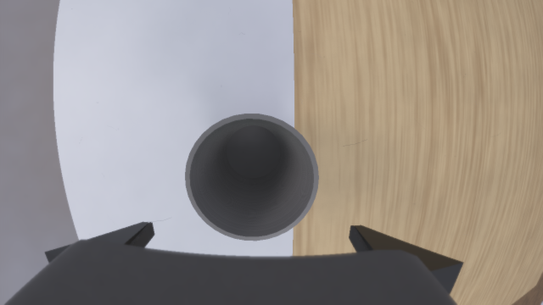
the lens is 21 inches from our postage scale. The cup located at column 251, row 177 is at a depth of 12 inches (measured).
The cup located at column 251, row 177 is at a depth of 12 inches.
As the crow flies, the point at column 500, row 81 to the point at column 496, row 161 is 6 inches.
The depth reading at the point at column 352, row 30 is 11 inches.
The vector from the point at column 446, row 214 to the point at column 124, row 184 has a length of 20 inches.
